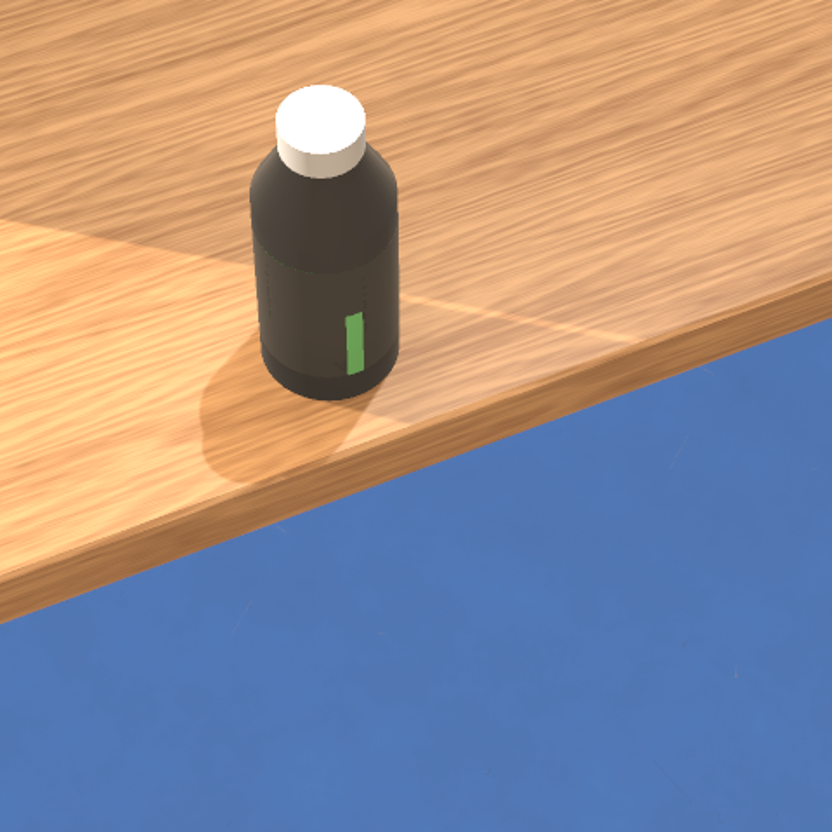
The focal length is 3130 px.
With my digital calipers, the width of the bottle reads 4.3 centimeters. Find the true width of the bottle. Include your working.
True span = 4.3 cm (given)
Answer: 4.3 cm
